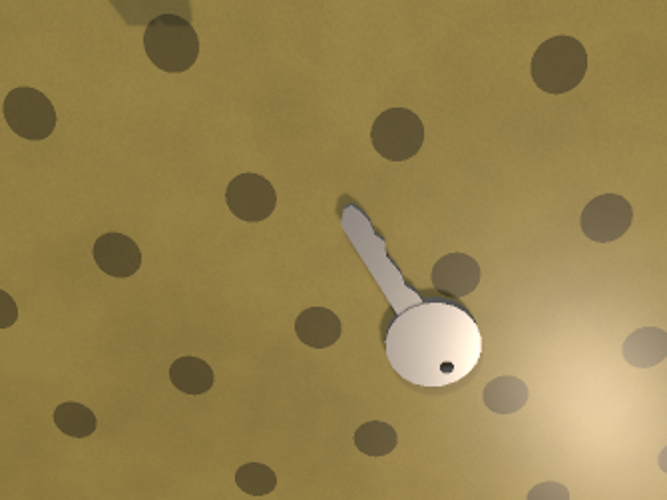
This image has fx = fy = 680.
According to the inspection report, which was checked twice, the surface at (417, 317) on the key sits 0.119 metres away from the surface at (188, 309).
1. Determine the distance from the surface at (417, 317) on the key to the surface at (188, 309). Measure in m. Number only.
0.119
